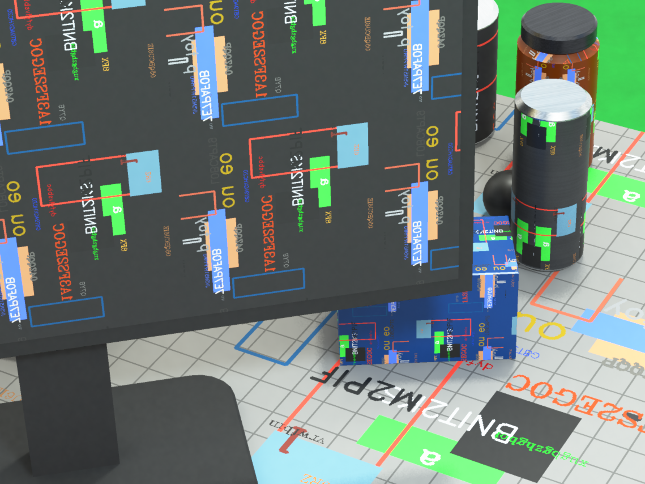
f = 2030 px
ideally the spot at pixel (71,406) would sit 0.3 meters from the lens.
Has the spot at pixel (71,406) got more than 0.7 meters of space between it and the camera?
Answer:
yes
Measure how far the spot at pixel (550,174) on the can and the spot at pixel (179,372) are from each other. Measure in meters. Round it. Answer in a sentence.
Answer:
That's roughly 0.3 meters.
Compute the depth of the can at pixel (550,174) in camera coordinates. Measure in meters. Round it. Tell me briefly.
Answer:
About 1.4 meters from the camera.
